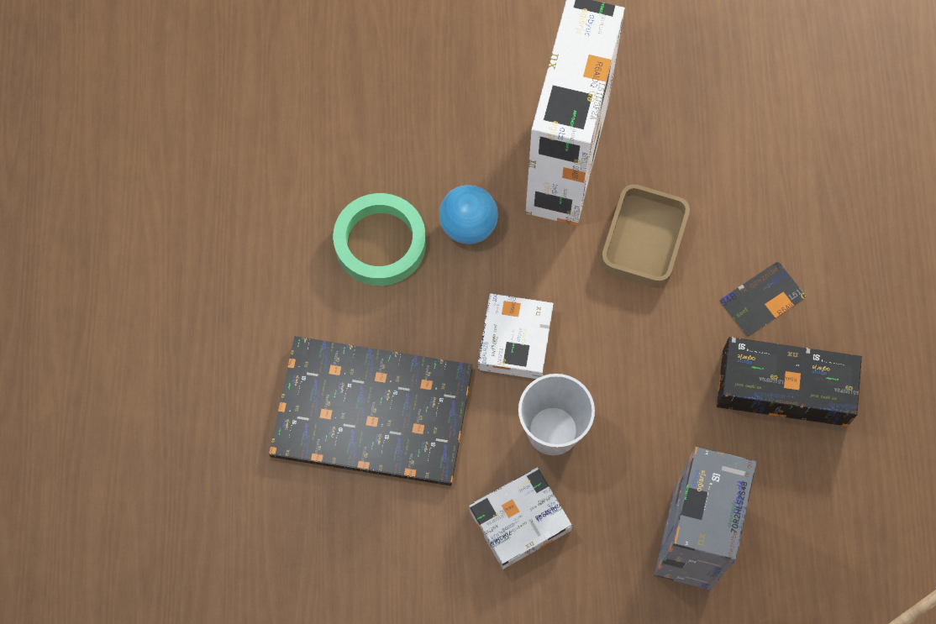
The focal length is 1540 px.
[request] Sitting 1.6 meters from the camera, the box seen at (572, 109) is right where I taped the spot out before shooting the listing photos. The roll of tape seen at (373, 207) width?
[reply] 0.1 meters
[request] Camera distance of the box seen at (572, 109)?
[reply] 1.6 meters from the camera.
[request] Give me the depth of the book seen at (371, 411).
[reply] It's 1.7 meters away.
